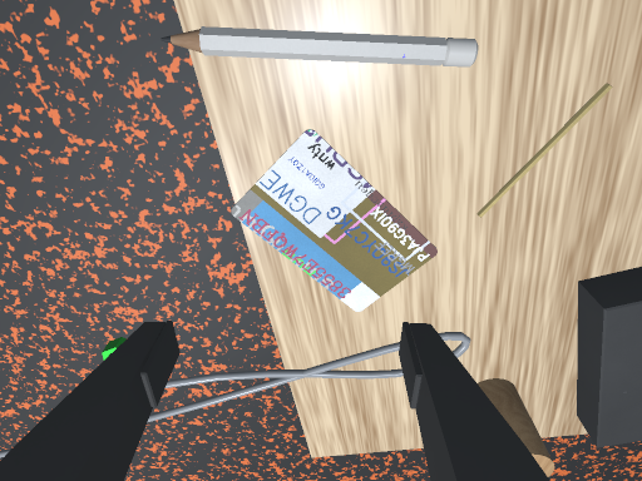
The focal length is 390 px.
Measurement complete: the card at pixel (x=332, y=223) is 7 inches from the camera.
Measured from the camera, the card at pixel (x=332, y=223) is 7 inches away.
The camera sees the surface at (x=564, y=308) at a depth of 8 inches.
